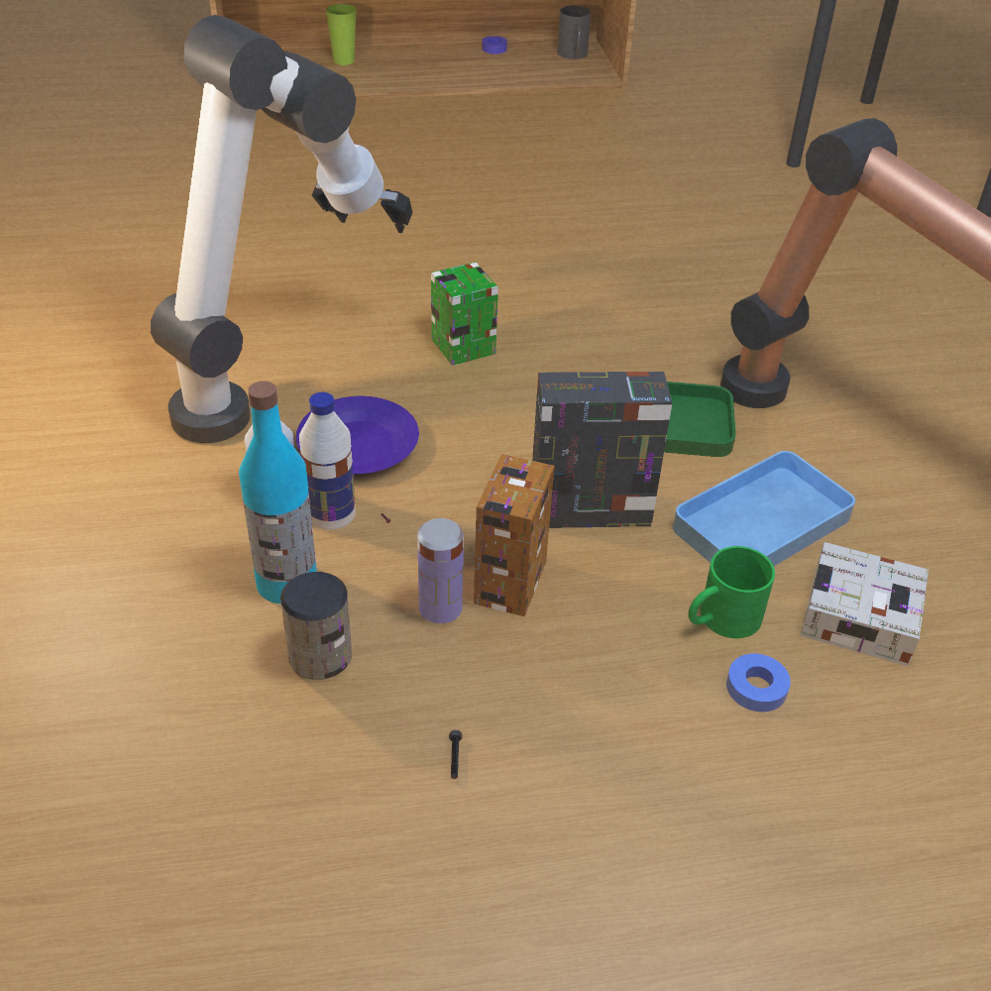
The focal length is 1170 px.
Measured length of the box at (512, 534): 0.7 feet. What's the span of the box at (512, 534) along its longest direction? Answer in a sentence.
The span of the box at (512, 534) along its longest direction is 0.7 feet.
